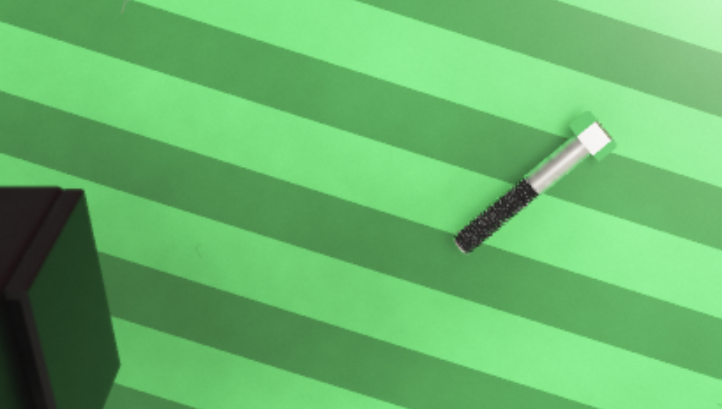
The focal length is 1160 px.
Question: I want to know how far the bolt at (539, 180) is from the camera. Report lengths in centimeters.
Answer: about 34.2 centimetres

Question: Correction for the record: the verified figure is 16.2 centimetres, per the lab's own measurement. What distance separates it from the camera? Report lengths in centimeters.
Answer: 16.2 centimetres

